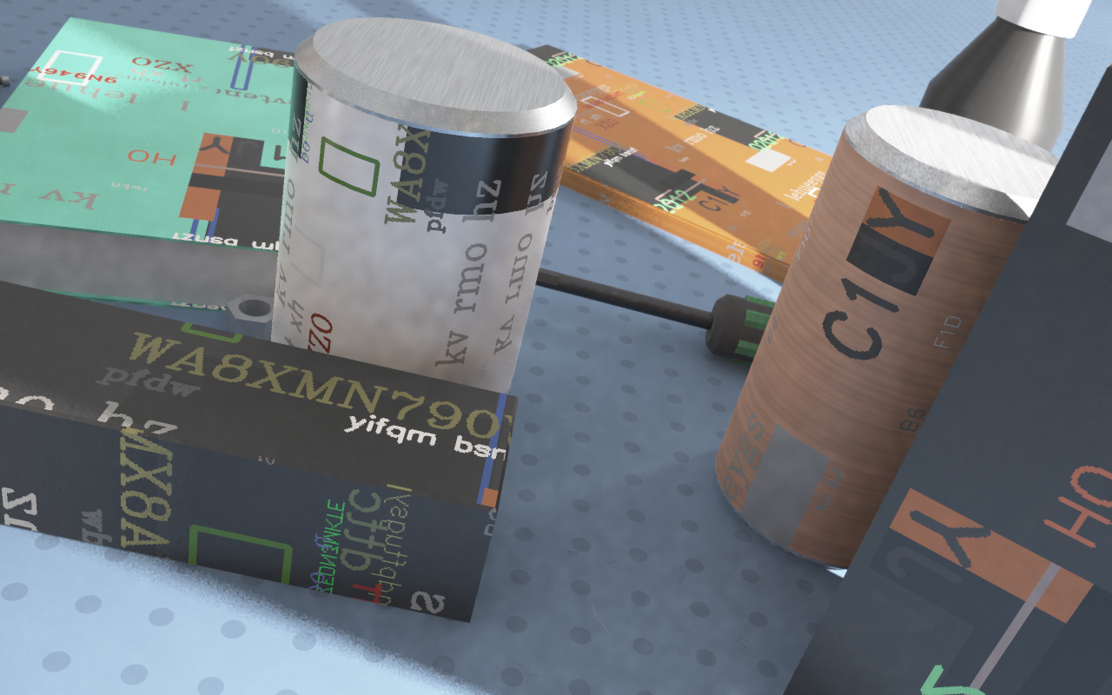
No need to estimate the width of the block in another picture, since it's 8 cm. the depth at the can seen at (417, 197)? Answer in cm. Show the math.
True size ≈ 7.0 cm
Opposite edges: (285, 166), (548, 225)
Apparent size = √((548 - 285)² + (225 - 166)²) = 270 px
Focal length ≈ 1020 px
Distance = focal length × true size / apparent size = 1020 × 7.0 / 270 = 26.4 cm
